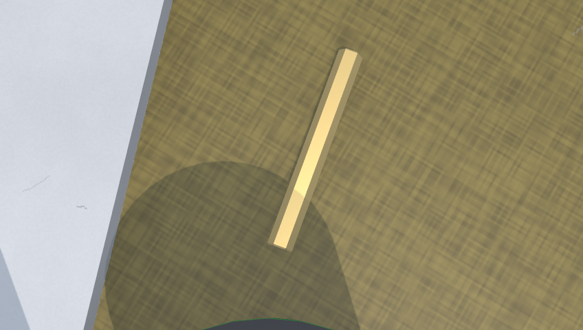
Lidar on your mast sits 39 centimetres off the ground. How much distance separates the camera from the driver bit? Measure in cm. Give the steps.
Real size ≈ 6.4 cm
Edge pixels: (279, 248), (352, 50)
Apparent size = √((352 - 279)² + (248 - 50)²) = 211 px
Focal length ≈ 920 px
Depth = focal length · real size / apparent size = 920 · 6.4 / 211 = 27.9 cm
